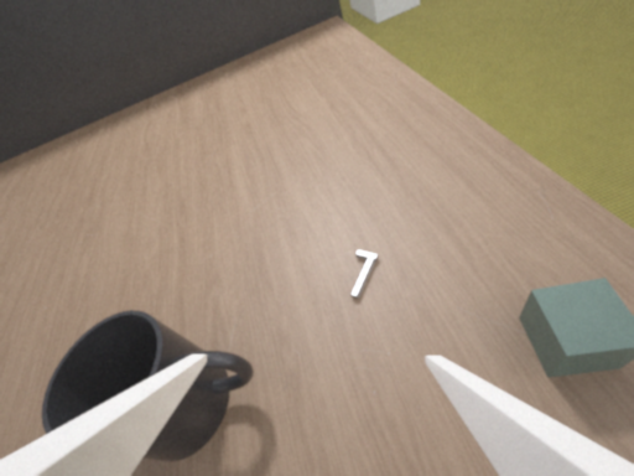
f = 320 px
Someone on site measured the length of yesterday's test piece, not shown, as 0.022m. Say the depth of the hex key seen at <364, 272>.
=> 0.269m
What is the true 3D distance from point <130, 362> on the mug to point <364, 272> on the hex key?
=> 0.192m
